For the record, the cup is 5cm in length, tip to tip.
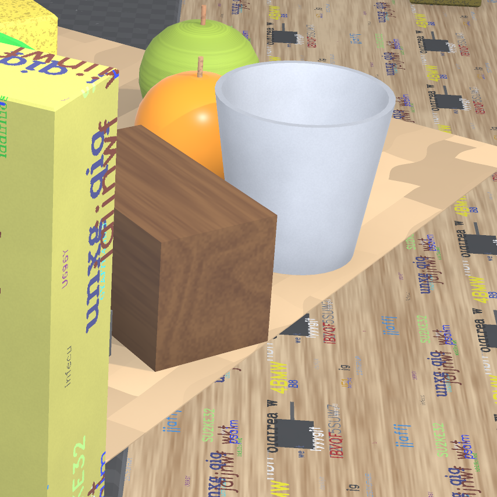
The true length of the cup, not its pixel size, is 5cm.
